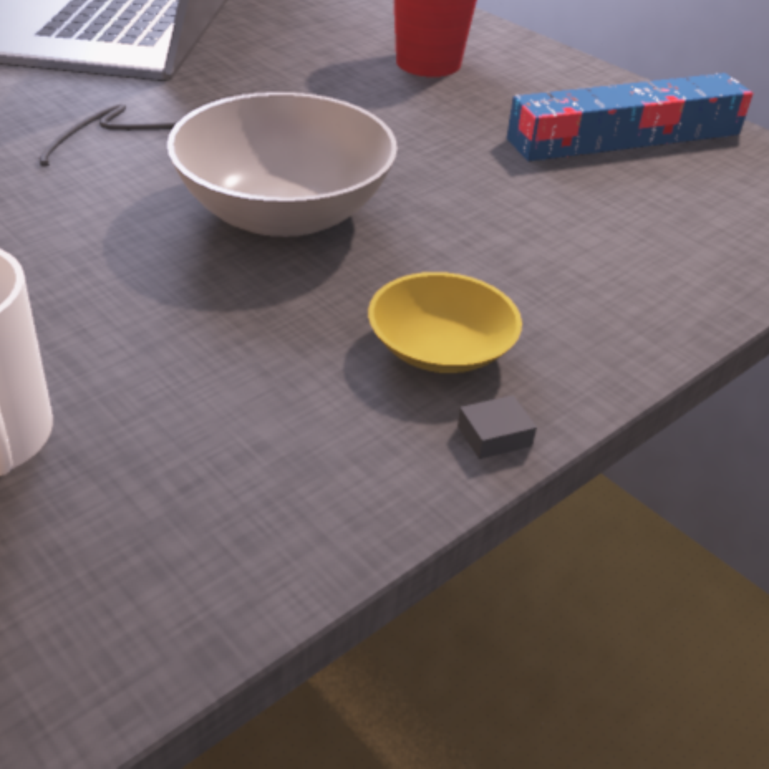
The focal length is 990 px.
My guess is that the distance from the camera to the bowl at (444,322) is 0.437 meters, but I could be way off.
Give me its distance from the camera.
About 0.597 meters
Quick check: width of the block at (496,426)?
About 0.035 meters
